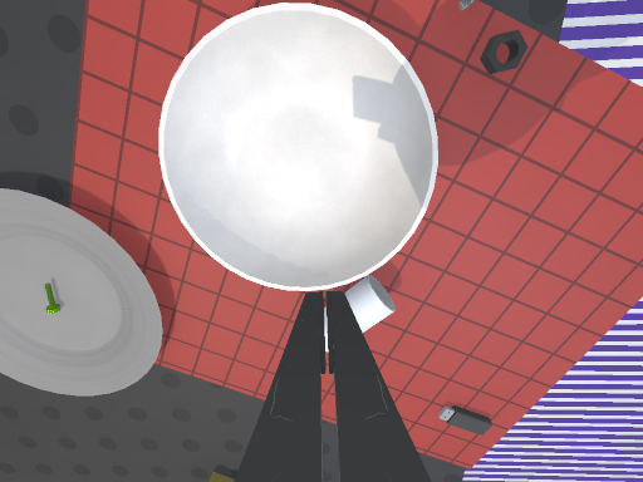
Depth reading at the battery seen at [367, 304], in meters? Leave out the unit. 0.217
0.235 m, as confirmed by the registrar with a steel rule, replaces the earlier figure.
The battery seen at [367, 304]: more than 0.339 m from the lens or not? no
